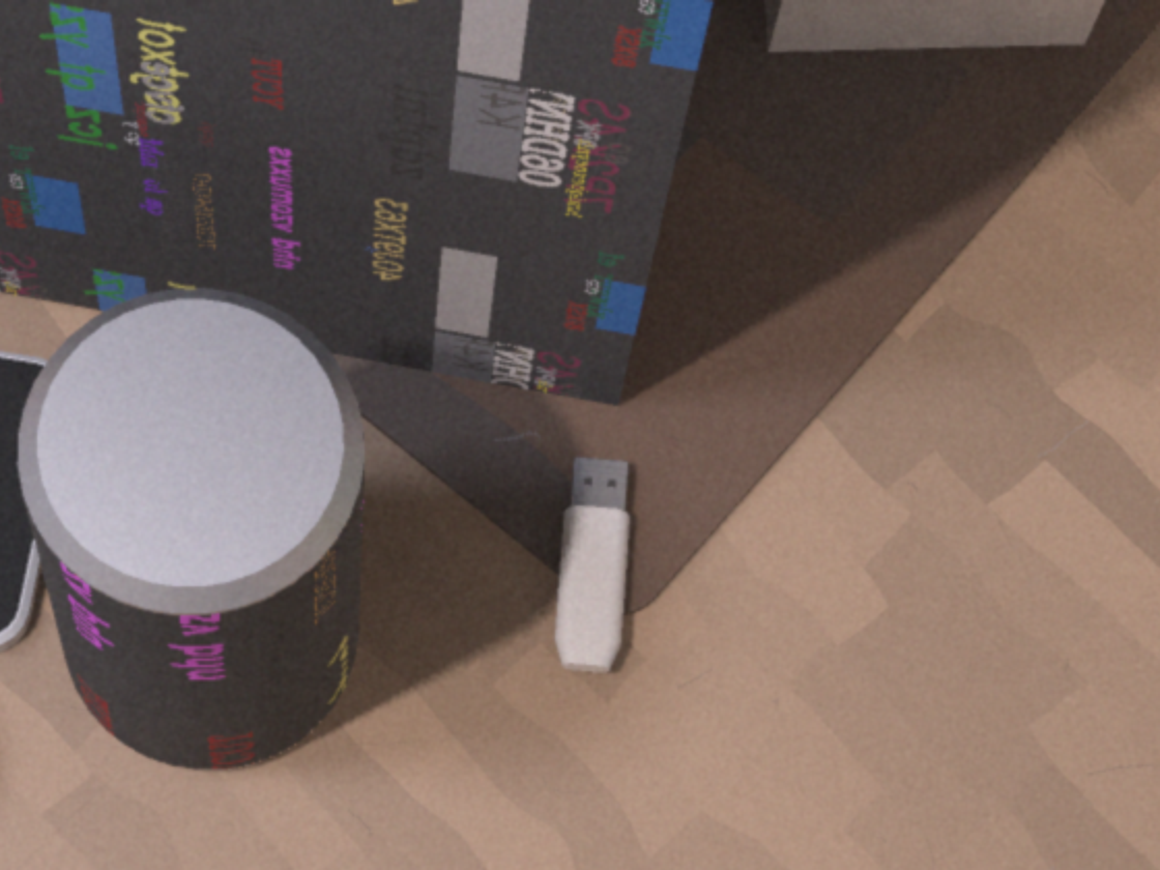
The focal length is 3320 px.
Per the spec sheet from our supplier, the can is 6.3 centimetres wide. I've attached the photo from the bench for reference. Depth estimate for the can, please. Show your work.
Actual size ≈ 6.3 cm (from the question)
Edges: (32, 529), (361, 529)
Size in pixels = 361 - 32 = 329 px
Distance = focal length * actual size / size in pixels = 3320 * 6.3 / 329 = 63.6 cm
